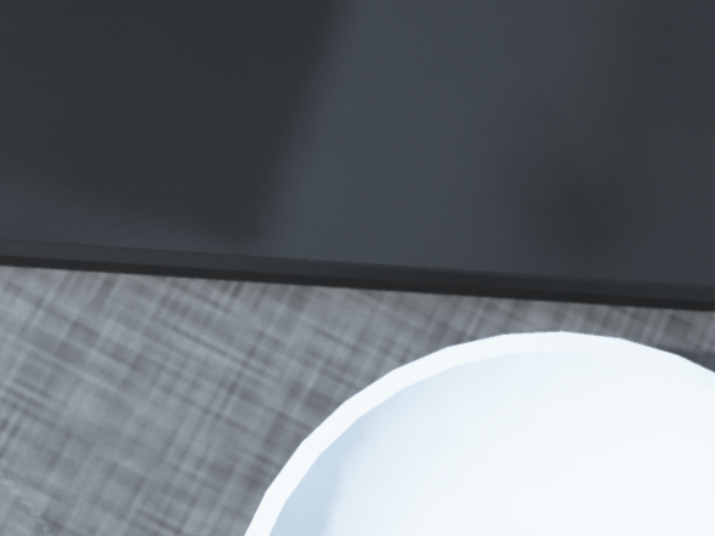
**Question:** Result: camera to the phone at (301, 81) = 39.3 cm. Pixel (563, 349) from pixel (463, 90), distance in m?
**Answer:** Straight line: 0.07 m.

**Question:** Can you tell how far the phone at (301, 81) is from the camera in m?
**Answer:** That's given as 0.393 m.

